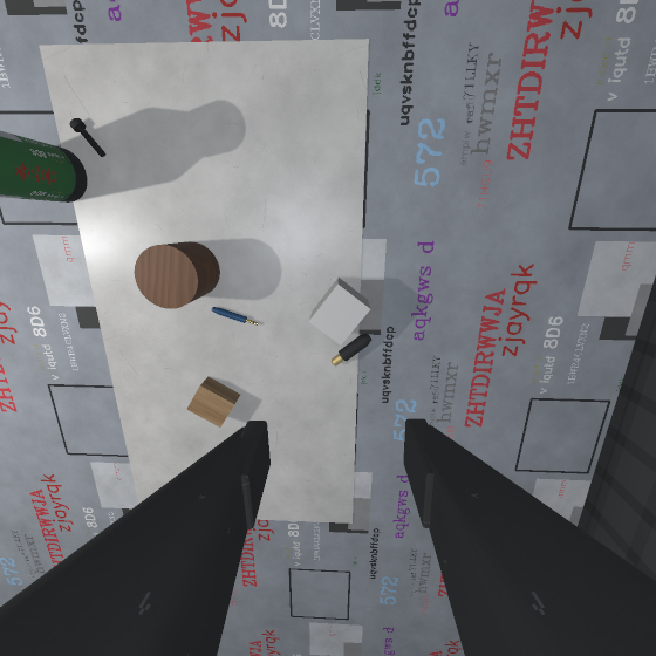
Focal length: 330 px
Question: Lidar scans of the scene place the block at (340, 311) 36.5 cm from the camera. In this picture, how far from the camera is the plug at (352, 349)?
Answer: About 41.4 cm.

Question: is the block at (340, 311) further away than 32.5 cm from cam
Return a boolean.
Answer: True

